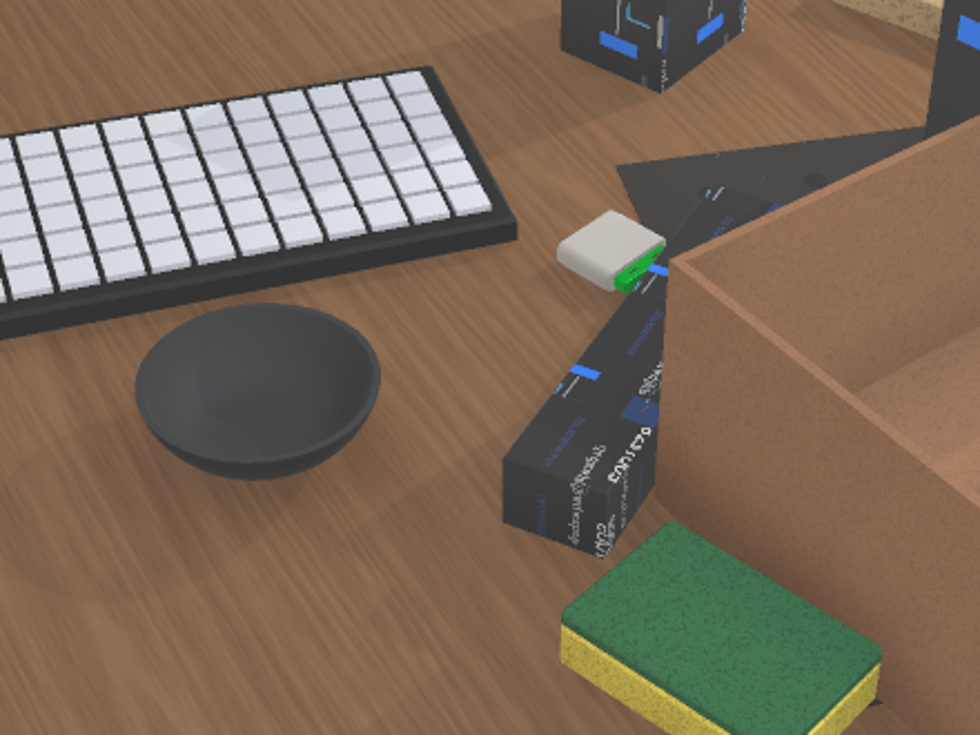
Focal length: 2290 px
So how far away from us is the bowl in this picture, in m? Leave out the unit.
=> 0.931
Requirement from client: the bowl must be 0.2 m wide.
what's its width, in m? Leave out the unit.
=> 0.093
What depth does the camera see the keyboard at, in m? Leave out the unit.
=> 0.992
